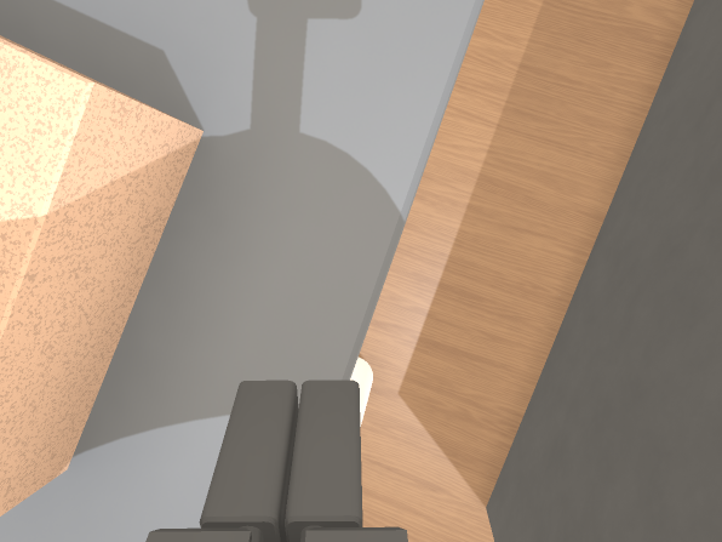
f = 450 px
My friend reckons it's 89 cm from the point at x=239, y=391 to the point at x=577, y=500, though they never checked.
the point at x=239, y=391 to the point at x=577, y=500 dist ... 73.6 cm
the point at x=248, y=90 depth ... 13.9 cm
